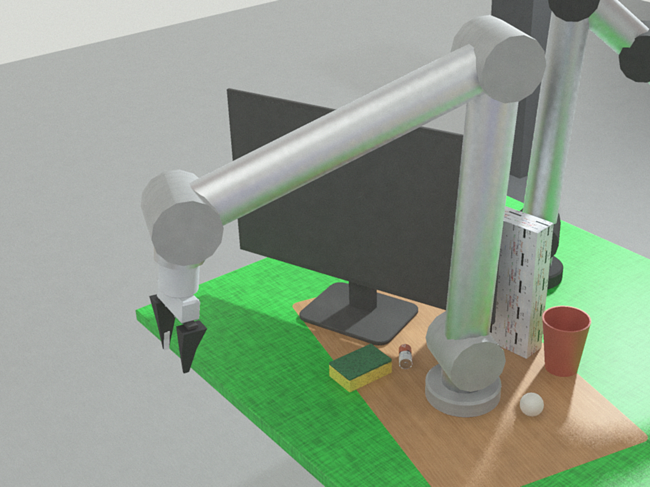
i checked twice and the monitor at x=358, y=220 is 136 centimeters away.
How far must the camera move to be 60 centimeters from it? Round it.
76 centimeters
